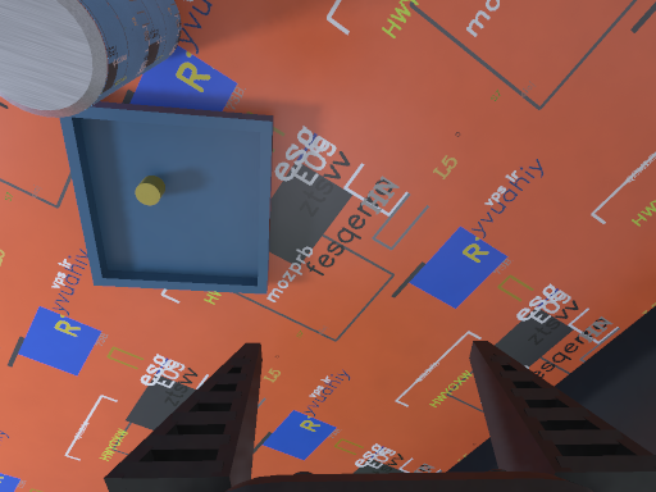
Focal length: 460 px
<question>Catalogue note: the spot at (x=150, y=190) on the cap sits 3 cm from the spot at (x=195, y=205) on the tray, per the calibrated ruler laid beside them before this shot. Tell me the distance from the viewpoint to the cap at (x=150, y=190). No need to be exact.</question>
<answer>About 27 cm.</answer>
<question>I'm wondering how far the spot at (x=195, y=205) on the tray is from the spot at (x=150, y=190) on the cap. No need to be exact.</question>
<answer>3 cm.</answer>
